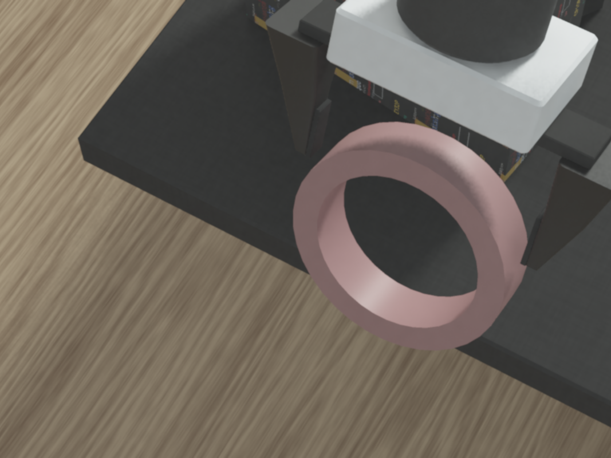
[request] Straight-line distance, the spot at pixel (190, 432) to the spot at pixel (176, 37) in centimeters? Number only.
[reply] 71.9
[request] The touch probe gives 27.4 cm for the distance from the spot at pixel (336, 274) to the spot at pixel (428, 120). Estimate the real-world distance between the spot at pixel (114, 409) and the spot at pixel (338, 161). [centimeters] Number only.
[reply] 103.8
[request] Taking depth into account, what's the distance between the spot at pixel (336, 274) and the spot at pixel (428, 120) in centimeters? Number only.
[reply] 27.4
